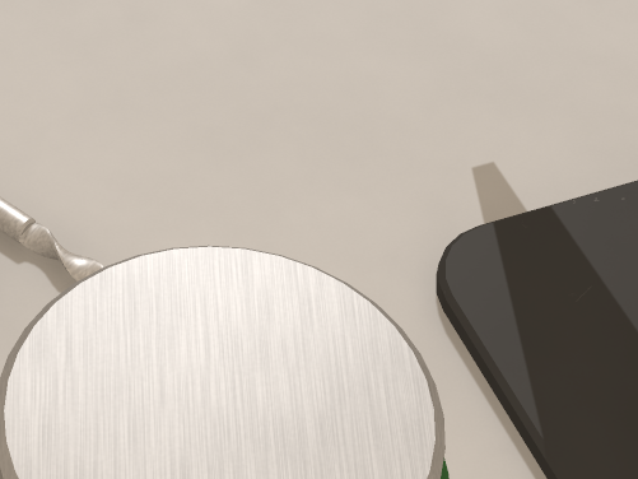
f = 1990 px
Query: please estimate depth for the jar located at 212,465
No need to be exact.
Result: About 0.33m from the camera.
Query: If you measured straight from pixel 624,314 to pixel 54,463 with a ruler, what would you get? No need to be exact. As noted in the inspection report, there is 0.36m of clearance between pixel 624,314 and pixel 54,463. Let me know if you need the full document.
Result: Straight line: 0.36m.
